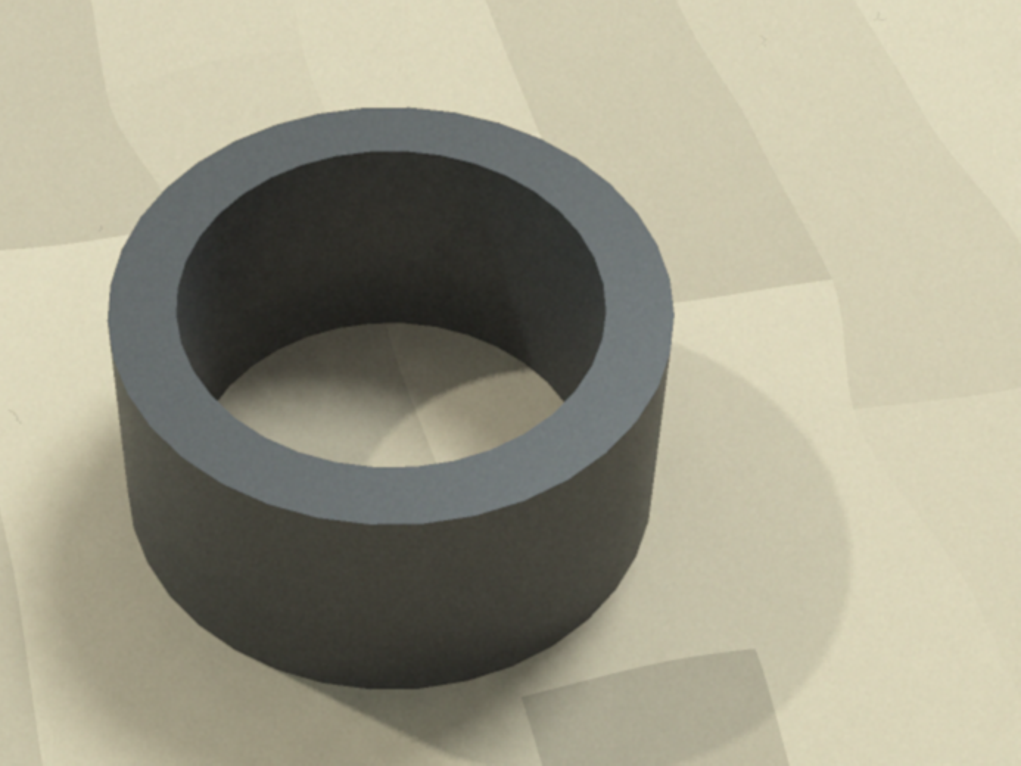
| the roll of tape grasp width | 9 cm. |
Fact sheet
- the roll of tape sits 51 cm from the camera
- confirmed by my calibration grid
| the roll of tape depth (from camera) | 51 cm. |
